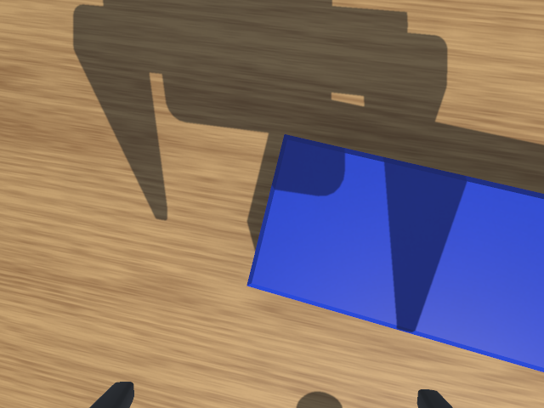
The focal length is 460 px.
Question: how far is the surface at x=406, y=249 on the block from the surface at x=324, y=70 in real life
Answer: about 2.5 inches

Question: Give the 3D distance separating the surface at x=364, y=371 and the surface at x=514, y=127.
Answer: about 3.5 inches

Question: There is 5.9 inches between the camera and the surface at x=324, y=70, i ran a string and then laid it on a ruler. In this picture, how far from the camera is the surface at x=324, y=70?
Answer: 5.9 inches

